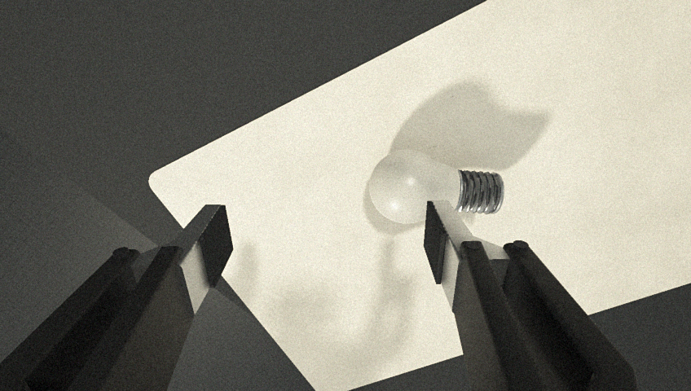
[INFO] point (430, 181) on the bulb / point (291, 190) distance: 3.7 in
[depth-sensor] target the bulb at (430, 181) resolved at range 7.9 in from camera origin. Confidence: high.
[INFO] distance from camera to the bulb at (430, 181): 7.9 in
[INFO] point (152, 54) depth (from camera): 8.2 in
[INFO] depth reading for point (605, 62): 8.2 in
